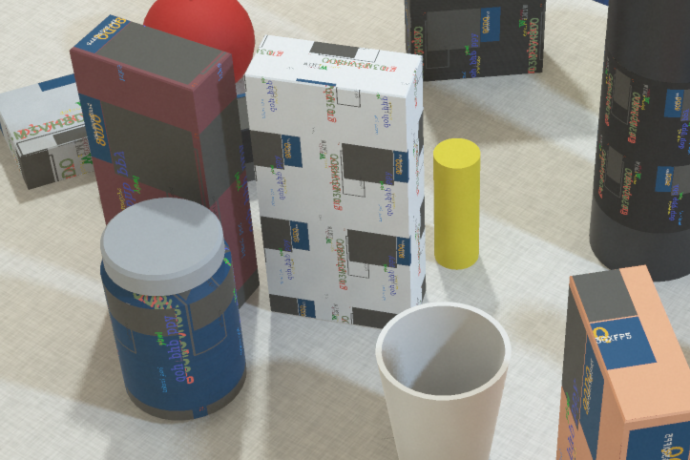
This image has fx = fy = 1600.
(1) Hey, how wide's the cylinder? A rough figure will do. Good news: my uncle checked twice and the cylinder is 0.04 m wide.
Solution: 0.04 m
